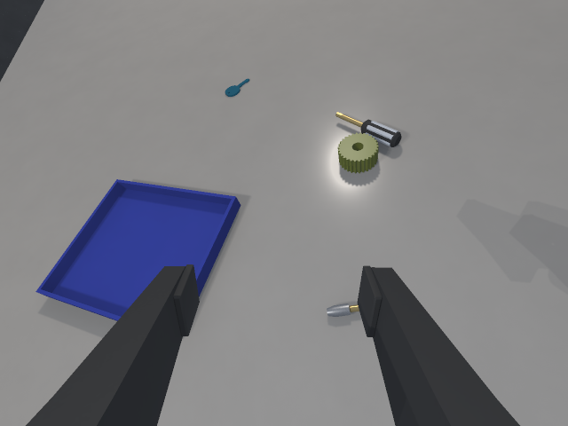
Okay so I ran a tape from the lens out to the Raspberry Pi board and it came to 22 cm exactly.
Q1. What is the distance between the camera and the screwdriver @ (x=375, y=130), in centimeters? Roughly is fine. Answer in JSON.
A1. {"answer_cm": 40}

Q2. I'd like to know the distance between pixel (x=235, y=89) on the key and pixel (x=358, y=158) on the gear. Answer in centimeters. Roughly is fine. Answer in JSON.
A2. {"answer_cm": 29}

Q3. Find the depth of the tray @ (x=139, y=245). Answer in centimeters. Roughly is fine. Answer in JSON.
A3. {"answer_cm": 40}

